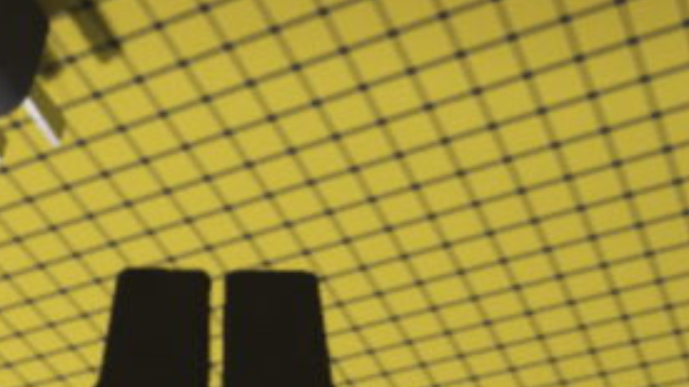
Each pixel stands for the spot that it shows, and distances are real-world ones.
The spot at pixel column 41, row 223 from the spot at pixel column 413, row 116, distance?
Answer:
approx. 8.4 centimeters
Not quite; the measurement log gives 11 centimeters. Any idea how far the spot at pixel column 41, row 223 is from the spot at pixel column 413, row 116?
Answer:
11 centimeters
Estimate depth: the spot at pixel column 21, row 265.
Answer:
approx. 31.5 centimeters
